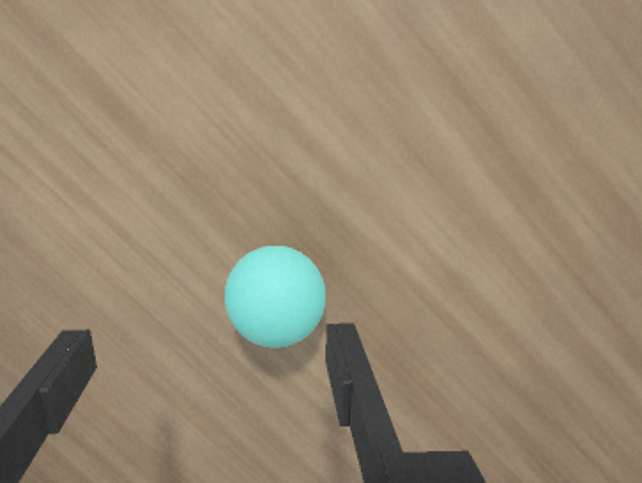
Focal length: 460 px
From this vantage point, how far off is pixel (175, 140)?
about 7.2 inches

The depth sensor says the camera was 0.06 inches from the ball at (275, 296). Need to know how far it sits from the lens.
0.06 inches can't be right. It looks like about 6.3 inches.

